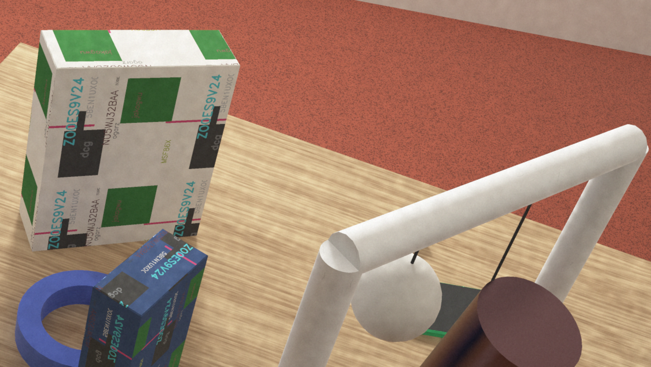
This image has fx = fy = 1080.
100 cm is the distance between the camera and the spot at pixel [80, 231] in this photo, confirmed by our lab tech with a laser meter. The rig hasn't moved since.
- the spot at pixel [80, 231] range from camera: 100 cm
